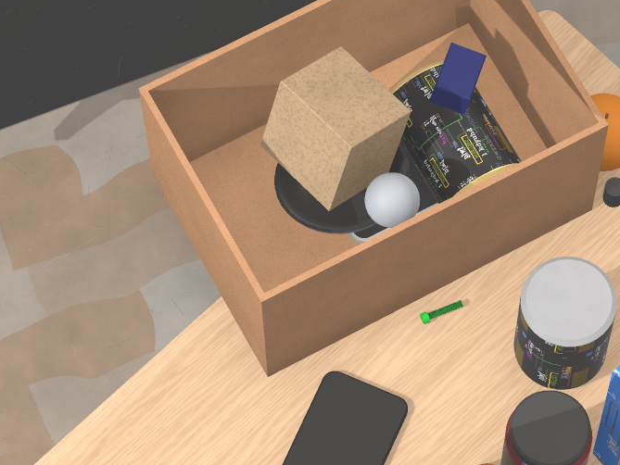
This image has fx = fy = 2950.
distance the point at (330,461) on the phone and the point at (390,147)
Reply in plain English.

My estimate is 0.25 m.

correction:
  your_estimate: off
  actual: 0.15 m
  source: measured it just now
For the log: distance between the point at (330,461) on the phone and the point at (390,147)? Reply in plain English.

No need to estimate: it's 0.15 m.

